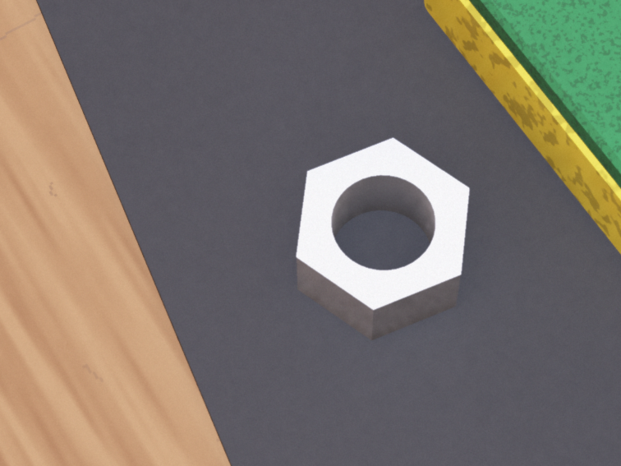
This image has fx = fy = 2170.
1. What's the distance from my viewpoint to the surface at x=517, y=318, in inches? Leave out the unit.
13.7
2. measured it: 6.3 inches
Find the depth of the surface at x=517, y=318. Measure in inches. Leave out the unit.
6.3
